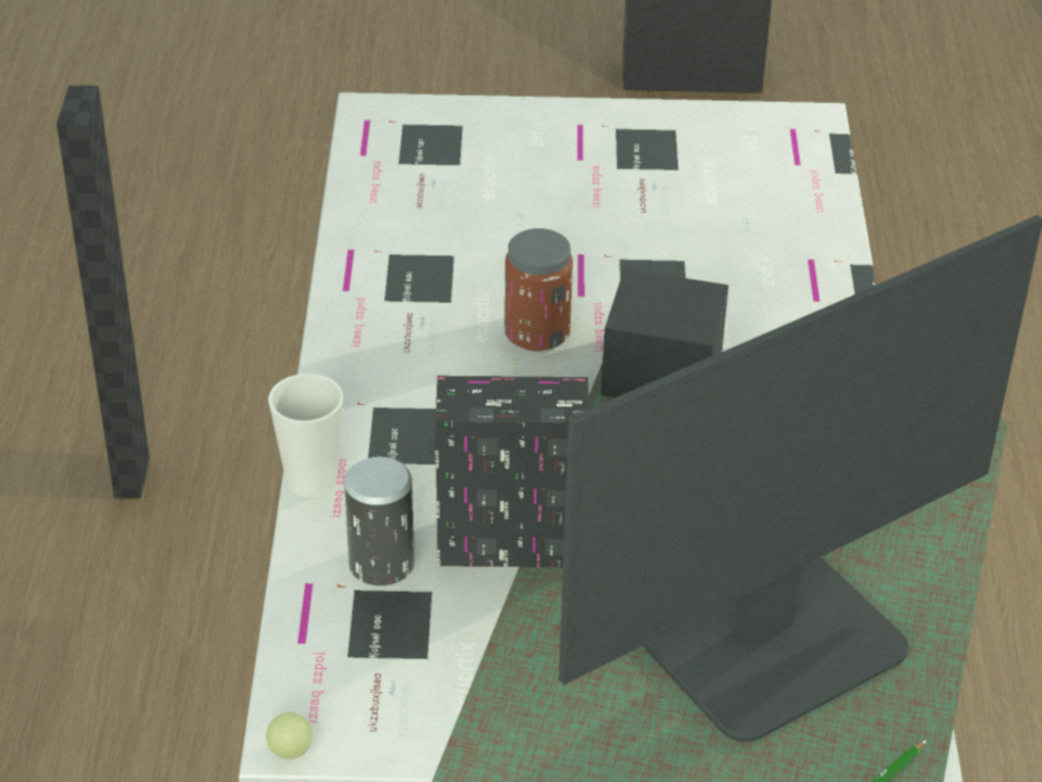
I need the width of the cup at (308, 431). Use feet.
0.2 feet
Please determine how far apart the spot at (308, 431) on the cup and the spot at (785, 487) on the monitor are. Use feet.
1.7 feet
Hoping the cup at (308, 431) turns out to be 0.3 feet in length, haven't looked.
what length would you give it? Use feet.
0.4 feet
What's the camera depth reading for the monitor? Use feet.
6.3 feet
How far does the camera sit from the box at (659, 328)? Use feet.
7.5 feet
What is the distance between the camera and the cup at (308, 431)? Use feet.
7 feet
